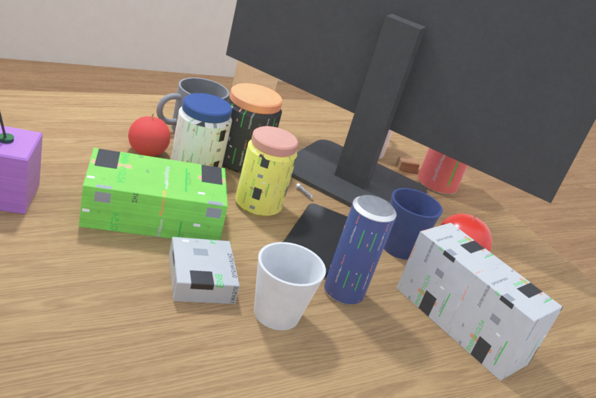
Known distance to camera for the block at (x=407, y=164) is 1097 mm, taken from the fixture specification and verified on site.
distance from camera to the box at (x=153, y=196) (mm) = 744
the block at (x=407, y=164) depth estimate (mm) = 1097
